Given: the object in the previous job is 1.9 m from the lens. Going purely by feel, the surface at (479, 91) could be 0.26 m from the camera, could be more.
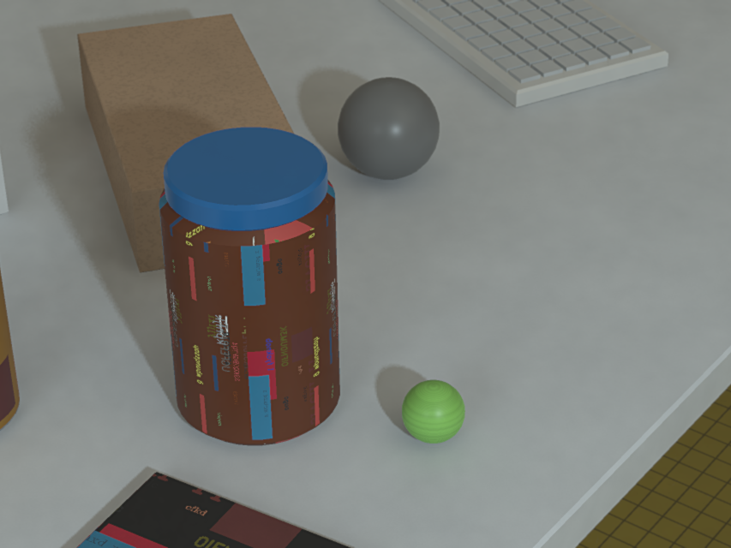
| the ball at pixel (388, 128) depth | 1.127 m |
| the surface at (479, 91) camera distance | 1.274 m |
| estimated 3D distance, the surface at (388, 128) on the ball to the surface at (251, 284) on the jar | 0.277 m |
